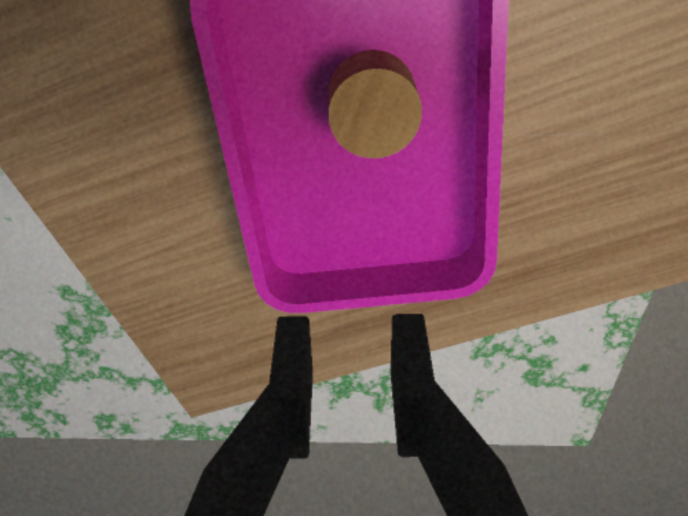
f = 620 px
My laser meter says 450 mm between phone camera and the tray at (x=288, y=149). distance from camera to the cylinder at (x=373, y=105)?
around 391 mm
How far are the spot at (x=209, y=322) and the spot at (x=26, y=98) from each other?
around 227 mm
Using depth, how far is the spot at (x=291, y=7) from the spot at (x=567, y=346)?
around 381 mm
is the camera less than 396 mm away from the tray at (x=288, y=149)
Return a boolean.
false
